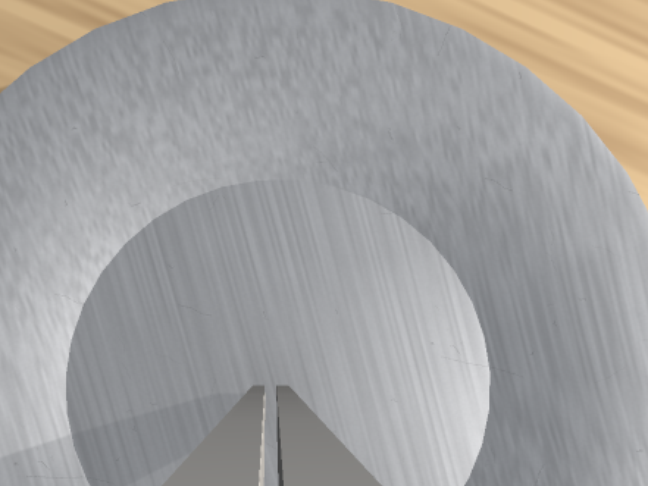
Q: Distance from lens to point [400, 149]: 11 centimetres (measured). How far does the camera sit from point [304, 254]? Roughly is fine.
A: The z-distance from the camera to point [304, 254] is 11 centimetres.
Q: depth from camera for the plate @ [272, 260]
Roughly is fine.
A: Measured from the camera, the plate @ [272, 260] is 11 centimetres away.
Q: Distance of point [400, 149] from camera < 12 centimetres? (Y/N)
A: Y
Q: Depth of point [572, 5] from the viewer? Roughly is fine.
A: Point [572, 5] is at a depth of 12 centimetres.
